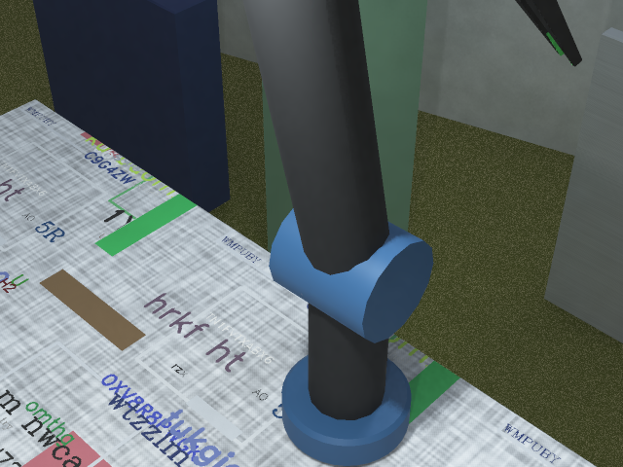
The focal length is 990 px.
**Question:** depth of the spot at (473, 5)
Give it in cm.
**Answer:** 264.4 cm

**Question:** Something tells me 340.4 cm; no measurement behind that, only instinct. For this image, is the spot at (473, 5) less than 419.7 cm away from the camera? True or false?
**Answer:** true

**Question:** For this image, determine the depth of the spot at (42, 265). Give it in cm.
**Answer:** 103.2 cm

